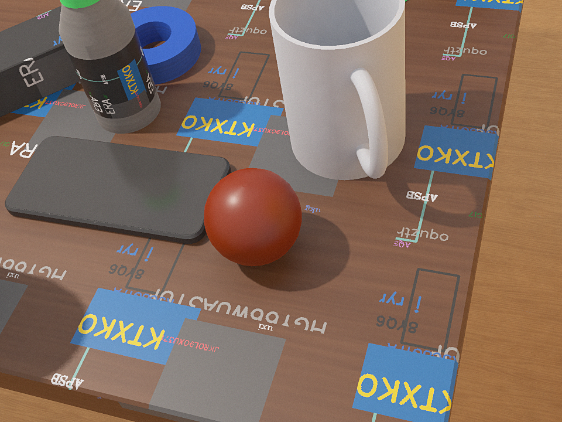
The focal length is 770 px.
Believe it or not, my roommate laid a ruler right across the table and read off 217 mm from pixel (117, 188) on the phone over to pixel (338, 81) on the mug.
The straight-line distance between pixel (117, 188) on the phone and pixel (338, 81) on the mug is 217 mm.
